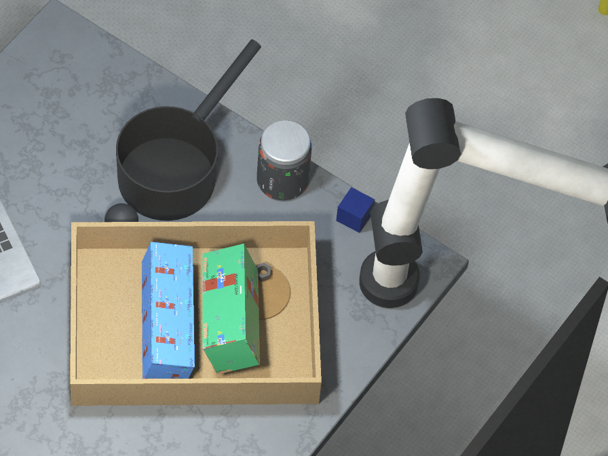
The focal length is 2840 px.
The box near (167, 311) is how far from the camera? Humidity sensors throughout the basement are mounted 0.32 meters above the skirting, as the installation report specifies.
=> 4.58 meters.
